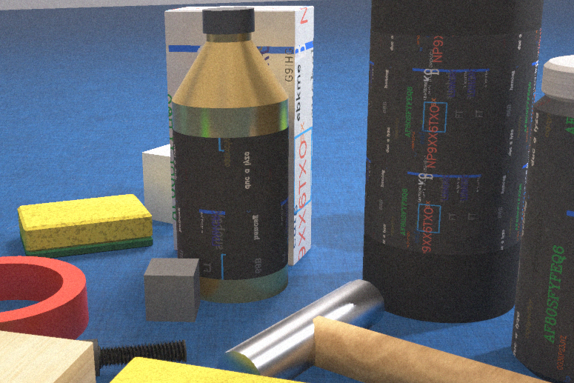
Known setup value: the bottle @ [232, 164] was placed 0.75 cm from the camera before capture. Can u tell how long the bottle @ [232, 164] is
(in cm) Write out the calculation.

0.75 cm can't be right, so I'll go by the picture.
Depth ~ 48.6 cm
Edges: (230, 7), (230, 303)
Size in pixels = 303 - 7 = 296 px
Focal length ~ 850 px
True size = depth * size in pixels / focal length = 48.6 * 296 / 850 = 16.9 cm
